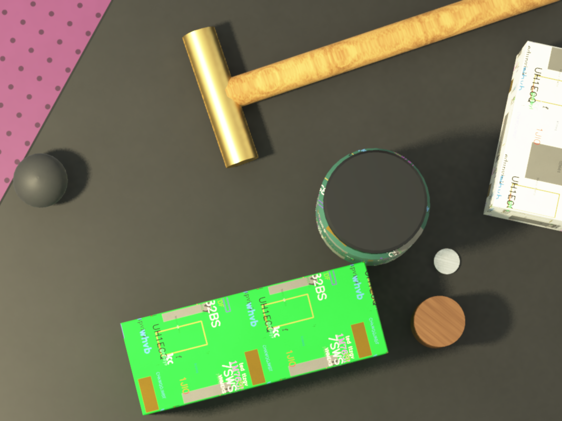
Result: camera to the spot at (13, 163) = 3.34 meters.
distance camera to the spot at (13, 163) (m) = 3.34
